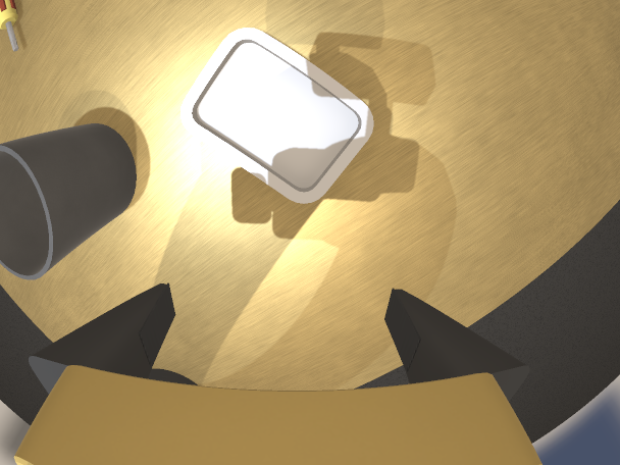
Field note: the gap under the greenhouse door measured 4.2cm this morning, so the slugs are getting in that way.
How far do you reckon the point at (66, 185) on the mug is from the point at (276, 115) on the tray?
13.2cm

